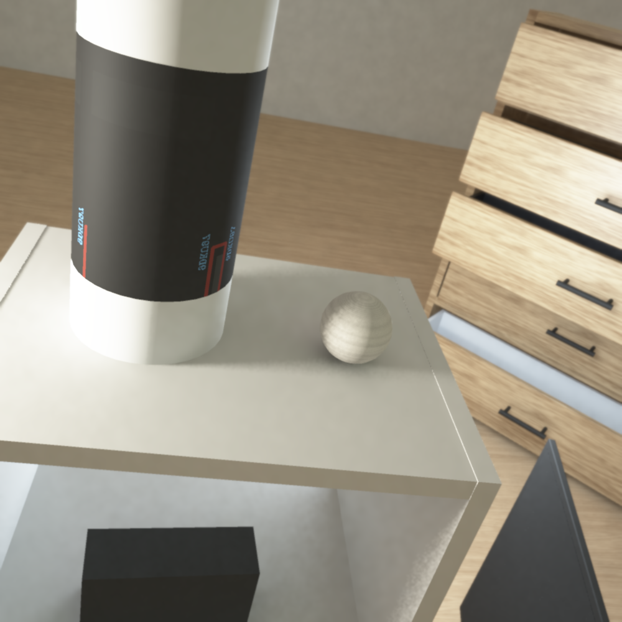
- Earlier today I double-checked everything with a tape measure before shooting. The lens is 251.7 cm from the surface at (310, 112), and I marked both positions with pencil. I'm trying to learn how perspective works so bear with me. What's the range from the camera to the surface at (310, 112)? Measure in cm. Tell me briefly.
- According to the information above, 251.7 cm.
